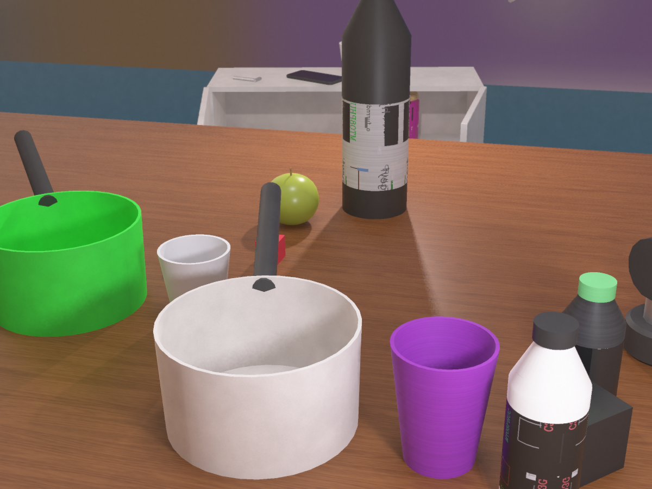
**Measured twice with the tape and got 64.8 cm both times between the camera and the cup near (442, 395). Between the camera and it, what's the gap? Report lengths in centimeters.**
64.8 centimeters

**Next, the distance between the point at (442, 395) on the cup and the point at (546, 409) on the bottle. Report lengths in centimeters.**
8.2 centimeters

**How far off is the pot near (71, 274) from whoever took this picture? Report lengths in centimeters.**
87.5 centimeters

